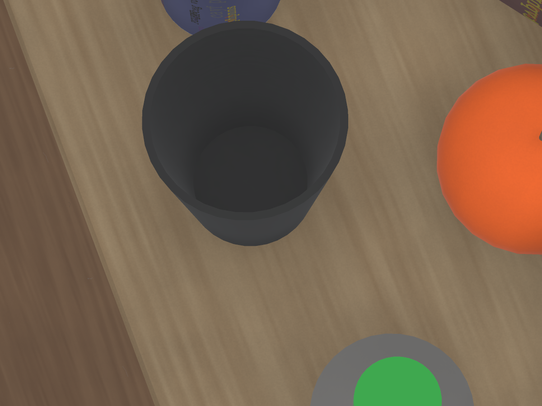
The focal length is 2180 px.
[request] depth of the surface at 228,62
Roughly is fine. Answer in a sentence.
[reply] The range from the camera to the surface at 228,62 is 33 inches.
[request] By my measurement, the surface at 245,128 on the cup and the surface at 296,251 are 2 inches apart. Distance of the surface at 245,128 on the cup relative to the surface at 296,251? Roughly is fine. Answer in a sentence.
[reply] Between the surface at 245,128 on the cup and the surface at 296,251, the distance is 2 inches.
